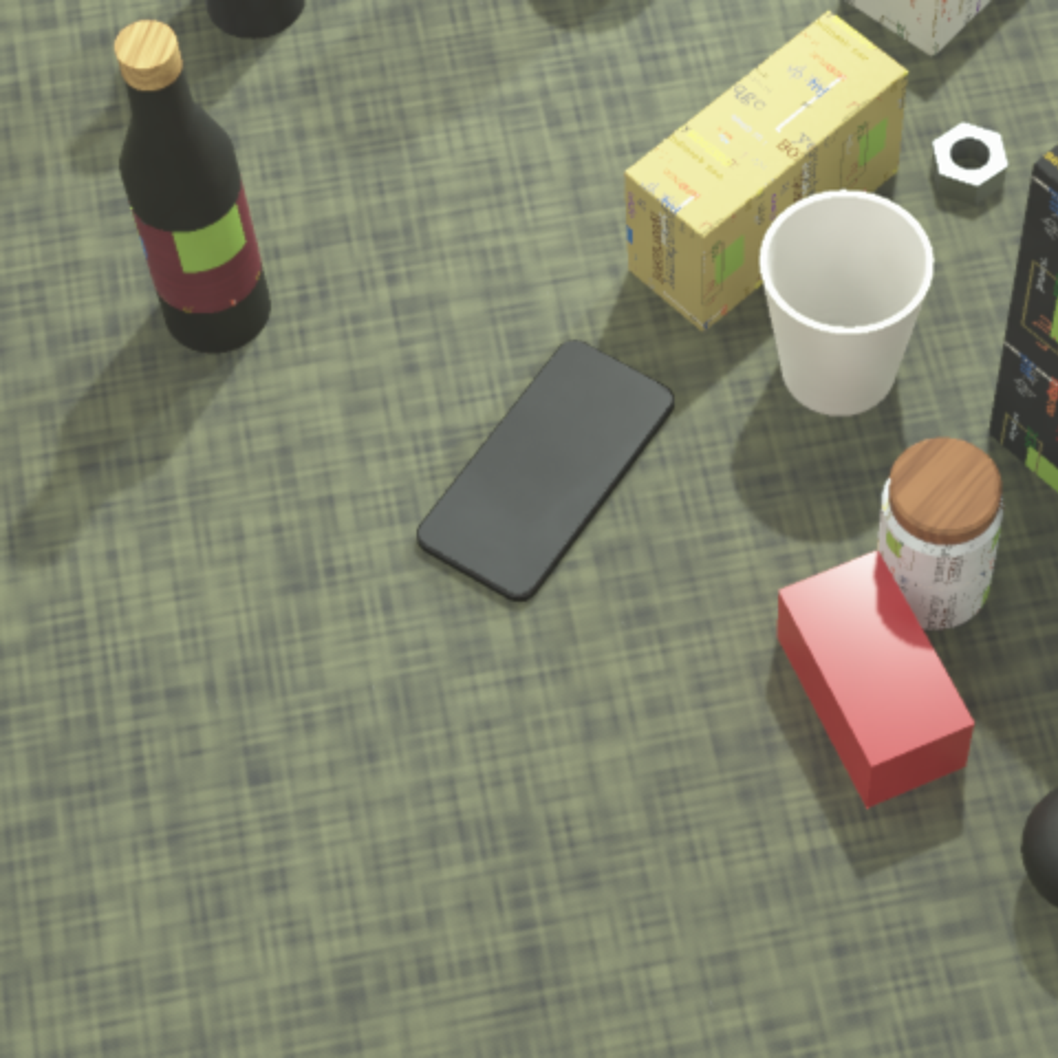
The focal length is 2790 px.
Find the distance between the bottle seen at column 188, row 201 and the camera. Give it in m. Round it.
1.4

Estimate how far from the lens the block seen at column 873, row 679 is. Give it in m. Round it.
1.4

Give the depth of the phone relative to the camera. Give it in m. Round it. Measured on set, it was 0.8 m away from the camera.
0.8

